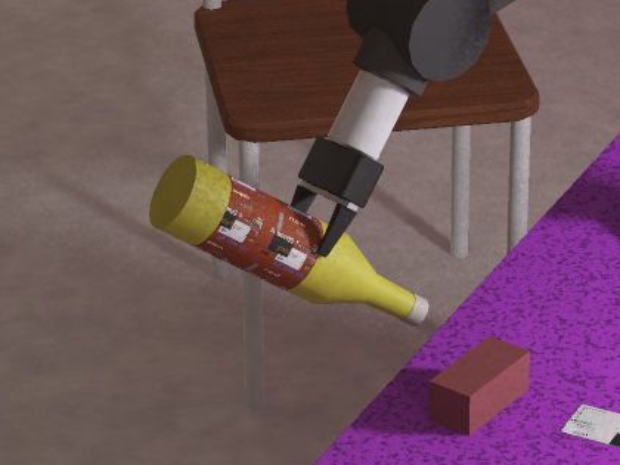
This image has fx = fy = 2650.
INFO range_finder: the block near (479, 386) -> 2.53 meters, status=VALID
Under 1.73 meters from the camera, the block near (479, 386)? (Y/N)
N

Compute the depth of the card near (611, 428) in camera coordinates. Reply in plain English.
2.54 meters.

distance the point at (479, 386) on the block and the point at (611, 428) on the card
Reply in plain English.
Straight line: 0.14 meters.

